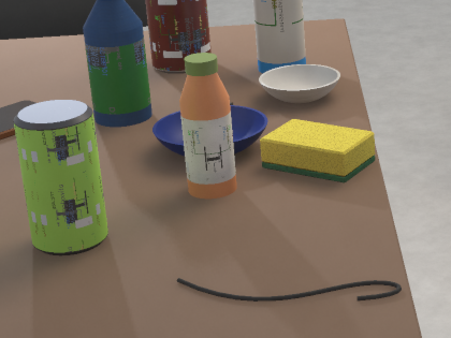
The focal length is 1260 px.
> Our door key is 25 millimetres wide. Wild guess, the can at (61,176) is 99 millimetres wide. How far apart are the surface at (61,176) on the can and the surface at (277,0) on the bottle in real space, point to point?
495 millimetres
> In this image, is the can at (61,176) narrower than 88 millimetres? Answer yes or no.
yes
